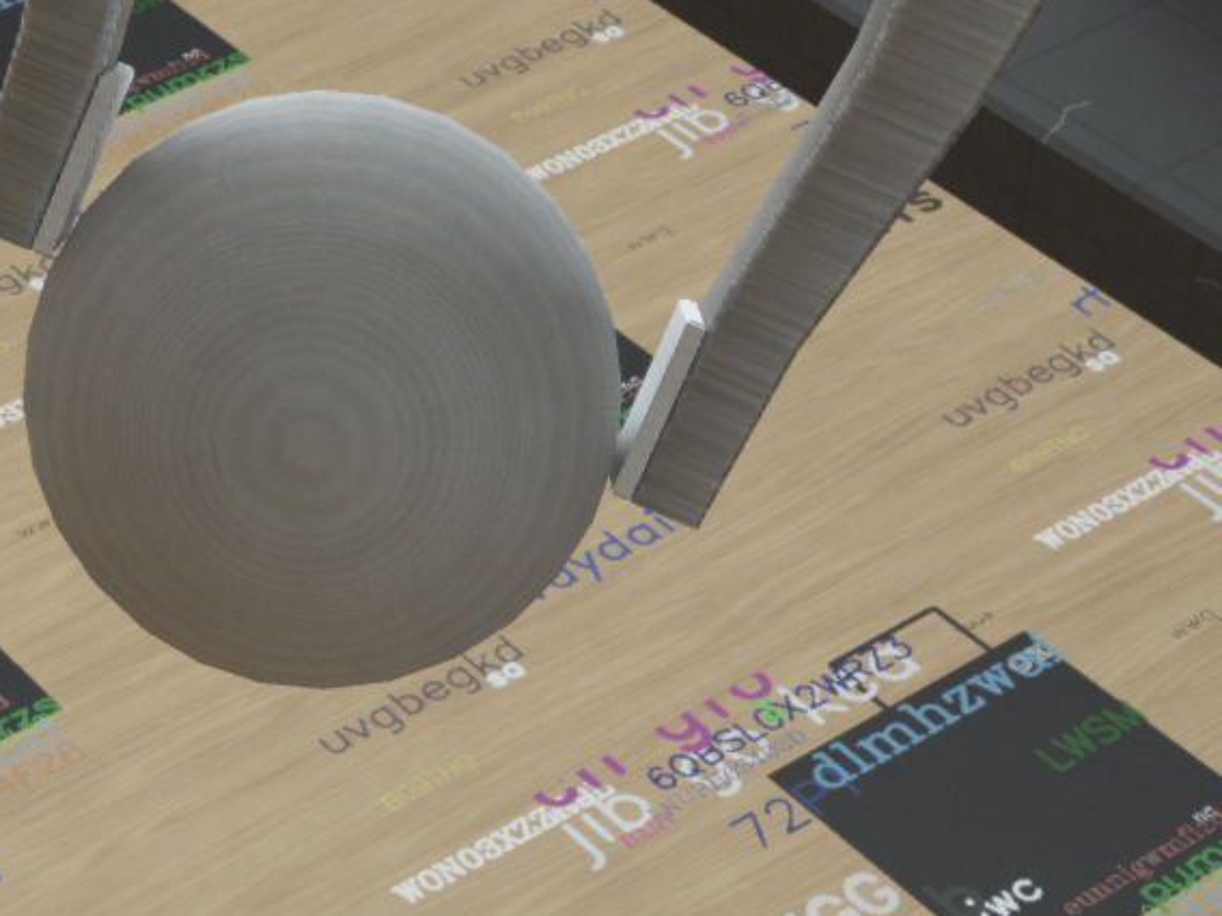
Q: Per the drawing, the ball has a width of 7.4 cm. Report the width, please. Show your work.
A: Actual size = 7.4 cm, as given
Answer: 7.4 cm
